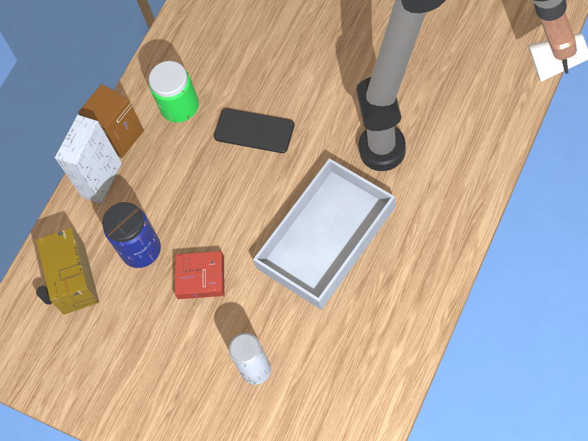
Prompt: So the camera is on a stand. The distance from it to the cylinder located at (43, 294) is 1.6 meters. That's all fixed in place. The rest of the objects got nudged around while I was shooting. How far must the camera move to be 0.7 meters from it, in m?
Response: 0.9 meters

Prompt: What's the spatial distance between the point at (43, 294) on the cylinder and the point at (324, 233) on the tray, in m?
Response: ~0.42 meters

